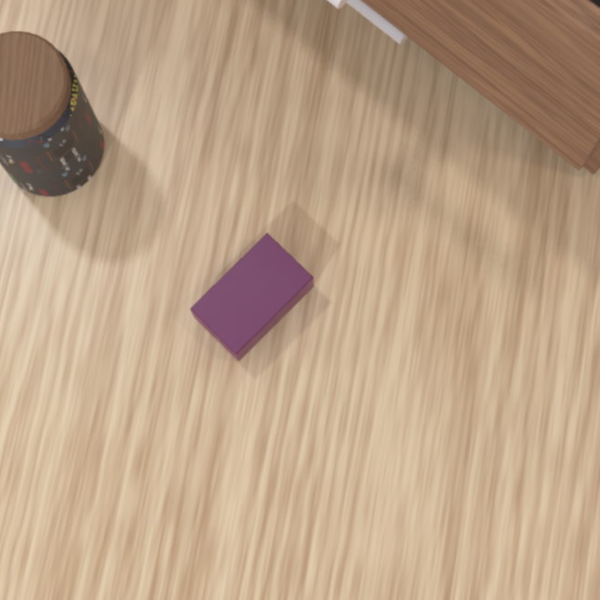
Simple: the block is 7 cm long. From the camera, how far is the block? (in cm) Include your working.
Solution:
True size = 7.0 cm (your figure)
Opposite edges: (213, 336), (291, 257)
Size in pixels = √((291 − 213)² + (336 − 257)²) = 111 px
Focal length ≈ 1420 px
Depth = focal length × true size / size in pixels = 1420 × 7.0 / 111 = 89.5 cm
